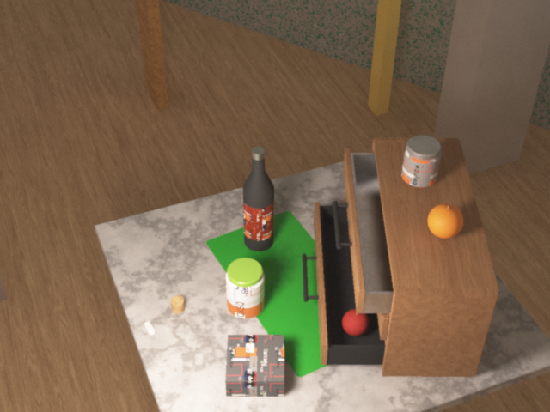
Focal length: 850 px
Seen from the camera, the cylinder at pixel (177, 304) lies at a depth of 2 m.
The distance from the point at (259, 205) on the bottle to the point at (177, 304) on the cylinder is 0.3 m.
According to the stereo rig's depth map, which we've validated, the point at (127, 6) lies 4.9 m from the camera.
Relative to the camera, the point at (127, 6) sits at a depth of 4.9 m.
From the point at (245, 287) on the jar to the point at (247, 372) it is 0.2 m.
